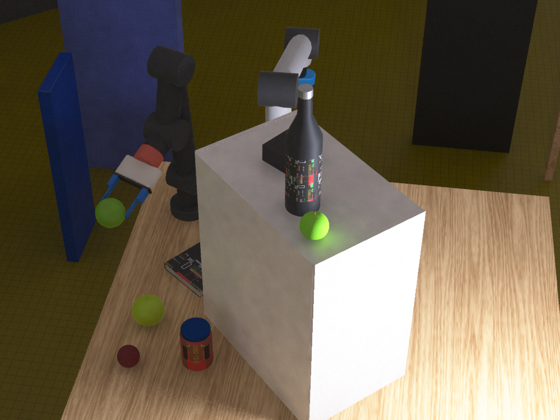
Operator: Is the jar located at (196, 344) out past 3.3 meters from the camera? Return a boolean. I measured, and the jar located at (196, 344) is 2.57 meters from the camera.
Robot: False.
